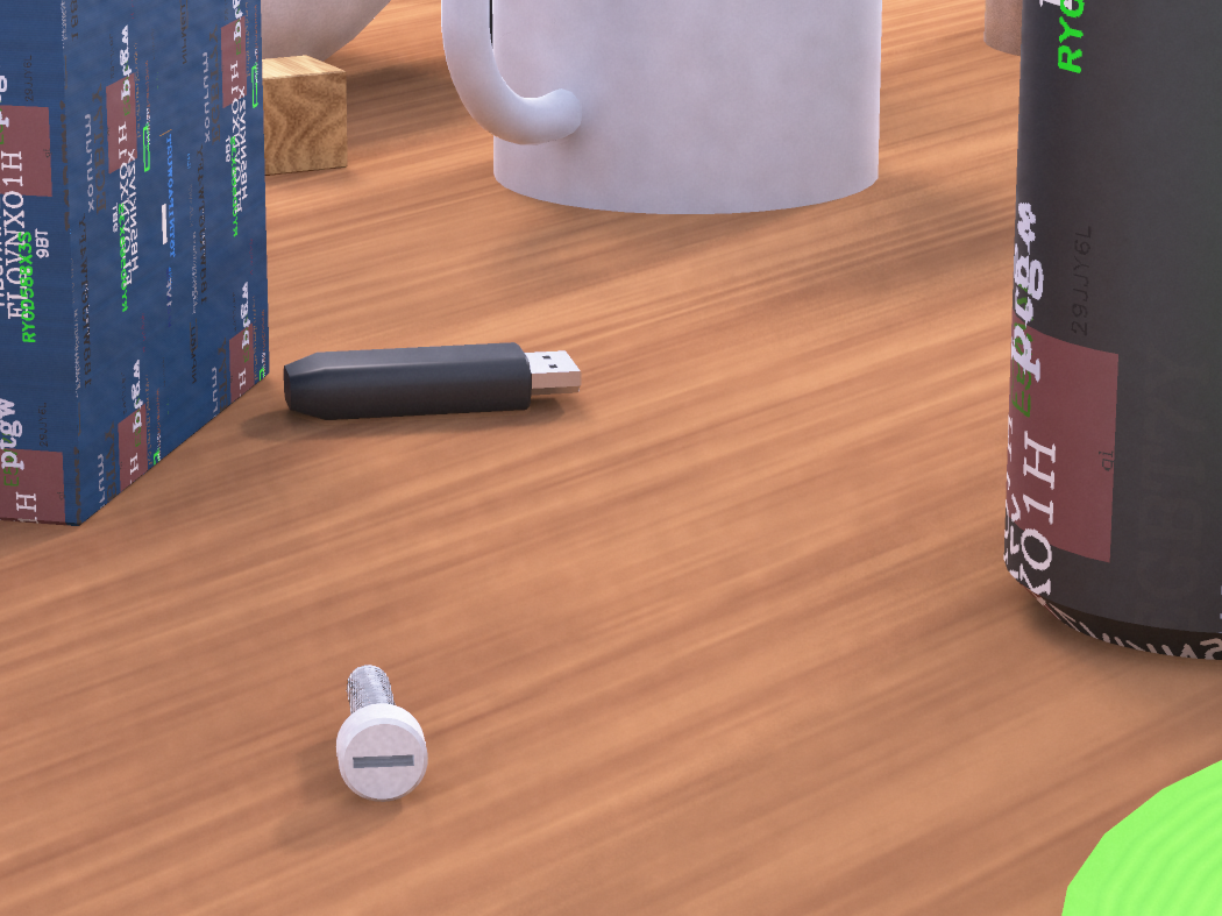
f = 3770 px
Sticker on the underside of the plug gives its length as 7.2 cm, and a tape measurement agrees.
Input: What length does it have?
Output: 7.2 cm
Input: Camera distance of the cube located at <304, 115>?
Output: Roughly 118 cm
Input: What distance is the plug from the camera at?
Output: Roughly 90.6 cm
